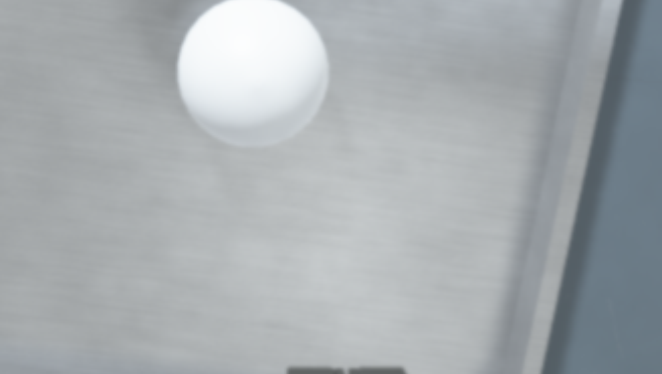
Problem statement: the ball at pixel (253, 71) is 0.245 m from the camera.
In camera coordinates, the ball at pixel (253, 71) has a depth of 0.245 m.
